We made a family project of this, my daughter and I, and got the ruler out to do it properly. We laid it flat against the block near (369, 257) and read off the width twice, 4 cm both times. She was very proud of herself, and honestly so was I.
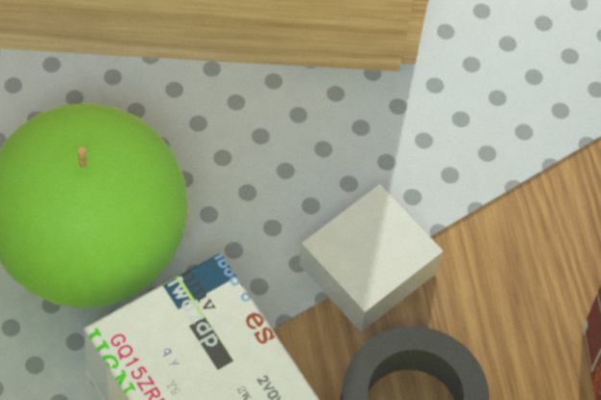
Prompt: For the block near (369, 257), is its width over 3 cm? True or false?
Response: true

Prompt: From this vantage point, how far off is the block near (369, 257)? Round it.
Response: ~84 cm

